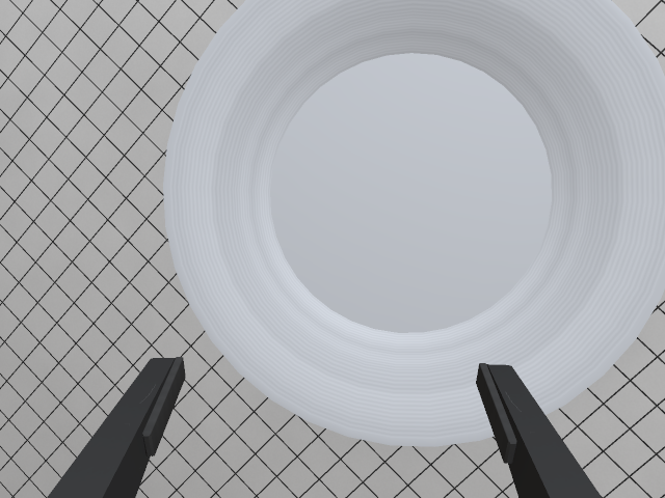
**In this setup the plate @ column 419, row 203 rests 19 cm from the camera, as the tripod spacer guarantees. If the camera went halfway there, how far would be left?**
9.5 cm

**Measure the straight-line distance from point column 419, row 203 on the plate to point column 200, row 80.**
9 cm

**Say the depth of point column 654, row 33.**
17.7 cm

